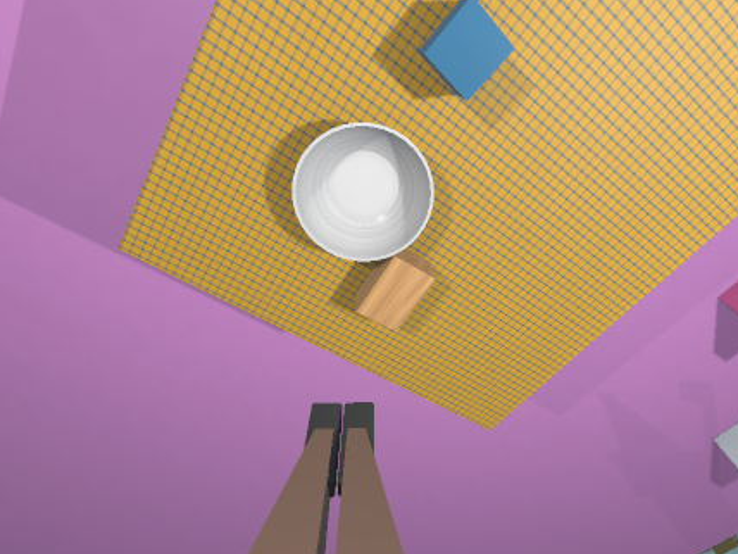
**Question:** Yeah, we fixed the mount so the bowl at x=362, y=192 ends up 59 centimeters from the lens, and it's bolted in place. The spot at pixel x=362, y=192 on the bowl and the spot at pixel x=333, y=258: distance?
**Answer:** approximately 11.4 centimeters

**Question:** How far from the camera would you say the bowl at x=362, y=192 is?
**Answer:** 59 centimeters

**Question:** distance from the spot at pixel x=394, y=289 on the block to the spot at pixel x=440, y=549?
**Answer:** approximately 311.6 centimeters

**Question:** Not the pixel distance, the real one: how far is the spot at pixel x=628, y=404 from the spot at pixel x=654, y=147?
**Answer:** approximately 218.9 centimeters

